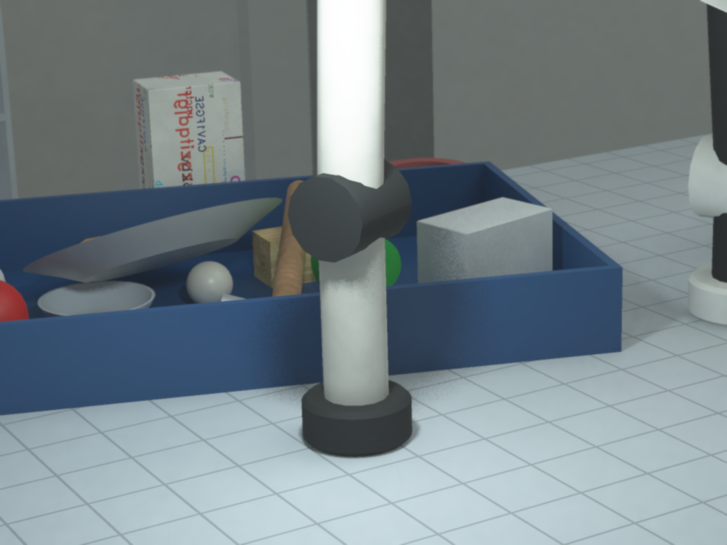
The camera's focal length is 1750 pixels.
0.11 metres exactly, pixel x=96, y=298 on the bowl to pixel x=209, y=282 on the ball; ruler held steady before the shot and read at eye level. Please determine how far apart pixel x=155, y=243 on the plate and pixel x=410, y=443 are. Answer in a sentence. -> It comes to 0.35 metres.
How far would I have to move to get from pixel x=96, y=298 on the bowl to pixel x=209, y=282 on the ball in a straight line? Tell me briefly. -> Based on your figure, 0.11 metres.
